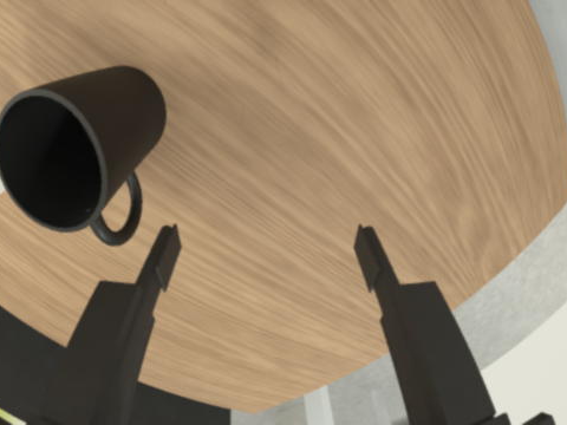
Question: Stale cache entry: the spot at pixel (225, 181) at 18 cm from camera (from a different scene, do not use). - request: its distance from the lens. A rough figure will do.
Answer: Depth: 23 cm.

